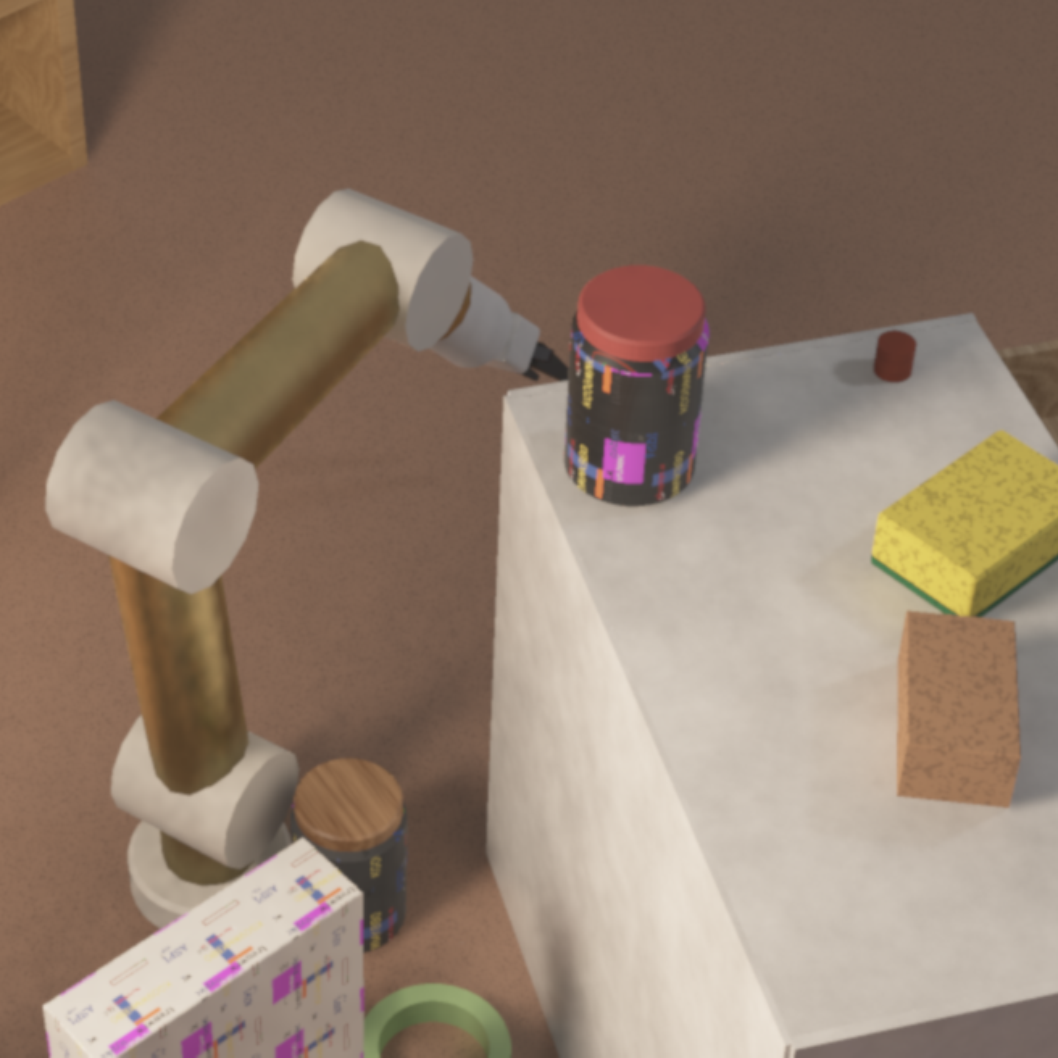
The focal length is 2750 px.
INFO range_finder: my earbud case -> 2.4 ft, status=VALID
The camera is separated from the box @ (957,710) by 4.8 ft.
